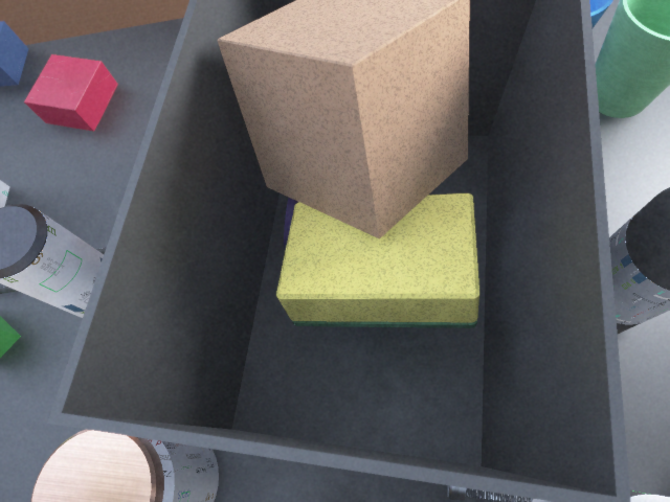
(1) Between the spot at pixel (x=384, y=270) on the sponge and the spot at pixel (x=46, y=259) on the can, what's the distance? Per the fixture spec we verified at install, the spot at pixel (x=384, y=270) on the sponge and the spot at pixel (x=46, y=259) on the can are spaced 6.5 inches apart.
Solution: The Euclidean distance from the spot at pixel (x=384, y=270) on the sponge to the spot at pixel (x=46, y=259) on the can measures 6.5 inches.
